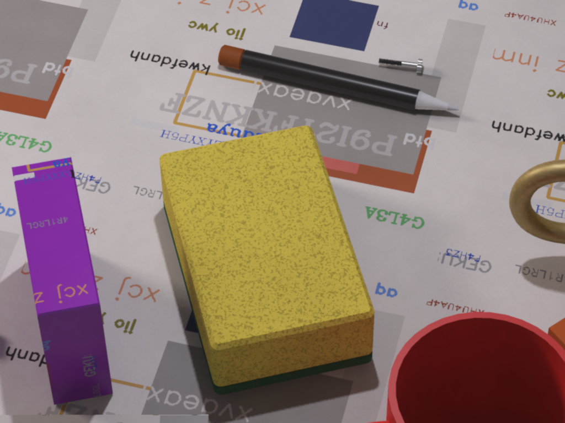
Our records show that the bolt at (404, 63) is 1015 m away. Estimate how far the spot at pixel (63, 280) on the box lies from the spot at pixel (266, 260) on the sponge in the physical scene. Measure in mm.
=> roughly 98 millimetres
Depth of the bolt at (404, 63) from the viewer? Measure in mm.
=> About 1015 millimetres, going by the photo. Is 1015 m a typo?
